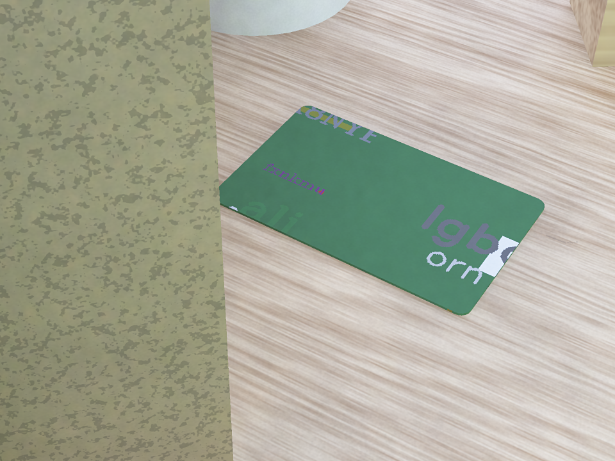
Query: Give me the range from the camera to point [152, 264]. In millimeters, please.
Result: 222 mm or so.
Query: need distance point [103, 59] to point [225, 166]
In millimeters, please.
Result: approx 168 mm
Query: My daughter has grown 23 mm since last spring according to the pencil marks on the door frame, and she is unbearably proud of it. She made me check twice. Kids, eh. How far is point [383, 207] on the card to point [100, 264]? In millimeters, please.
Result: 138 mm or so.
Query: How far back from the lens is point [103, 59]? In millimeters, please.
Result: Close to 187 mm.
